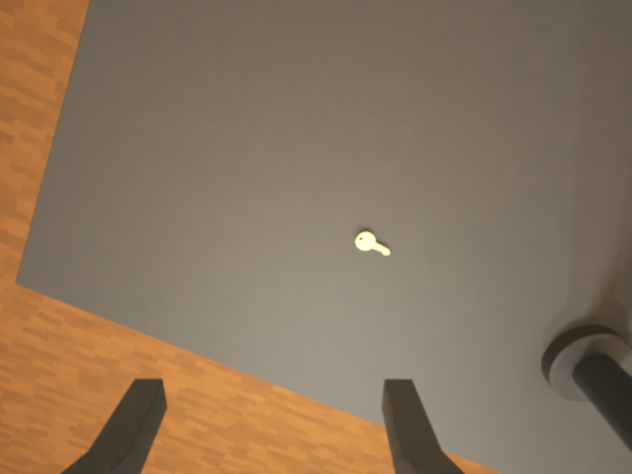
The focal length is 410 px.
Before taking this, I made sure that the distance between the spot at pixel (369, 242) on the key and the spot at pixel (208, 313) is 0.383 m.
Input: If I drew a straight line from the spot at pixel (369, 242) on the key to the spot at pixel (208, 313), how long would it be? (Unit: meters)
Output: 0.383
